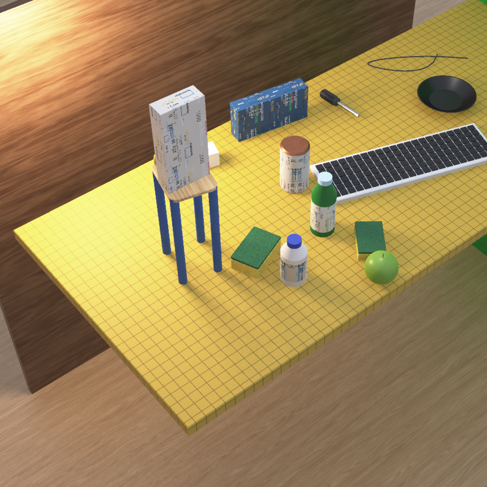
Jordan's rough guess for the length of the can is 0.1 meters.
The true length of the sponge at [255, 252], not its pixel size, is 0.11 meters.
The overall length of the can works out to 0.13 meters.
